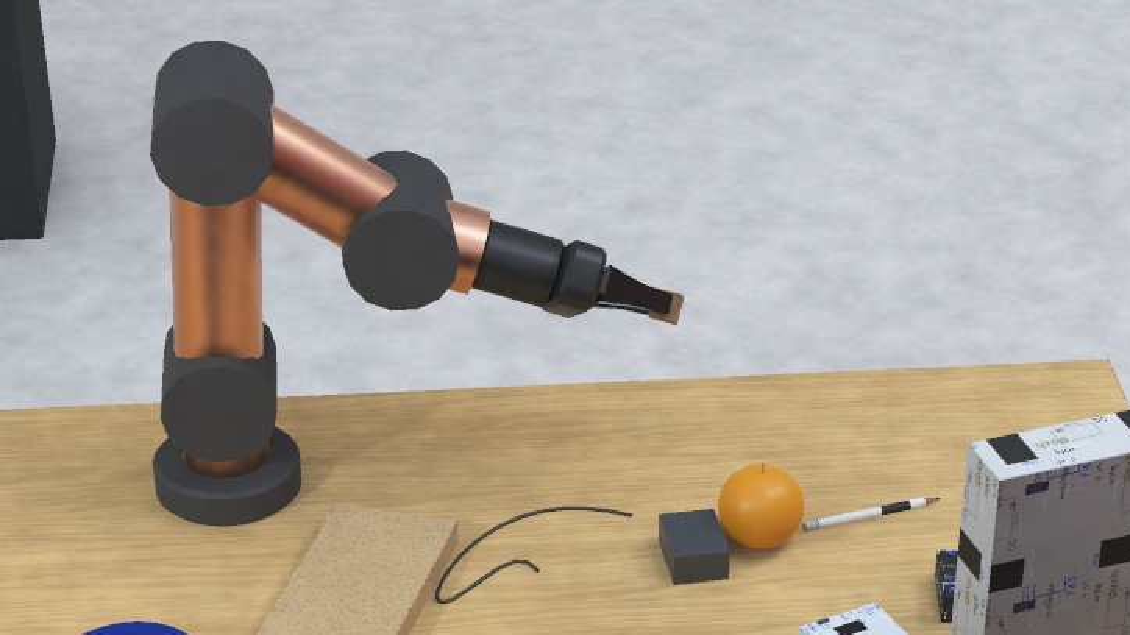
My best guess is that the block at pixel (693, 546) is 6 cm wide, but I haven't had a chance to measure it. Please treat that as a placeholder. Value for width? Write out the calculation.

Depth ≈ 244.0 cm
Edge pixels: (663, 549), (726, 543)
Span in the image = √((726 − 663)² + (549 − 543)²) = 63 px
Focal length ≈ 2860 px
True span = depth × span in the image ÷ focal length = 244.0 × 63 ÷ 2860 = 5.4 cm
